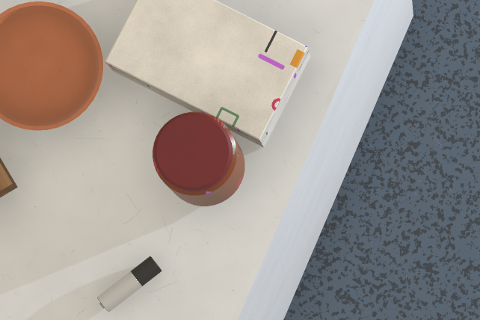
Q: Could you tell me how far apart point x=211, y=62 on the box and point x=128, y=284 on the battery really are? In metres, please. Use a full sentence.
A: Measured in 3D, the distance from point x=211, y=62 on the box to point x=128, y=284 on the battery is 0.18 m.
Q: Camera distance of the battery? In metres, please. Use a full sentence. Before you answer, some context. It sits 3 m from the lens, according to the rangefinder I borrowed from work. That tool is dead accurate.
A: The distance between the lens and the battery is 3 m.
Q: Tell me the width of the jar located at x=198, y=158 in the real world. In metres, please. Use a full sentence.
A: In reality, the jar located at x=198, y=158 is 0.06 m wide.
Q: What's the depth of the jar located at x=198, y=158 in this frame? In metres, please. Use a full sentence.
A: The scene depth at the jar located at x=198, y=158 is 2.88 m.
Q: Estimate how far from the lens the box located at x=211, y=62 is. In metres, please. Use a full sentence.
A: The distance from the camera to the box located at x=211, y=62 is 2.96 m.
